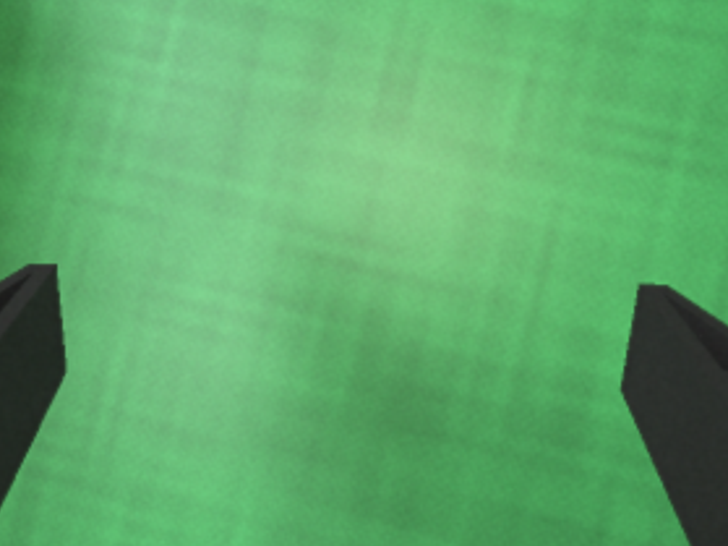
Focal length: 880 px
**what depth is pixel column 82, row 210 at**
About 18.8cm.

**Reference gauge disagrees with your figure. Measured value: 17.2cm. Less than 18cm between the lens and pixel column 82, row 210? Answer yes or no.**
Yes.

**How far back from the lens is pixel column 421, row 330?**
About 16.6cm.

